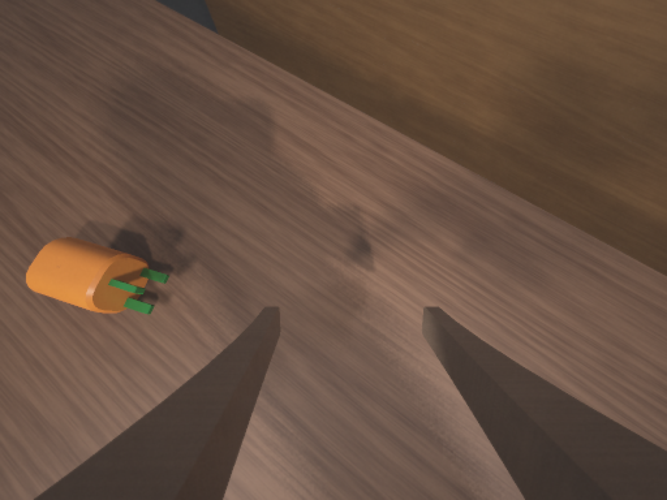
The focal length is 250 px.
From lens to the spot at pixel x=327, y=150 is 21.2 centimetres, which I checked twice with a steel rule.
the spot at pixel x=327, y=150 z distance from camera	21.2 centimetres
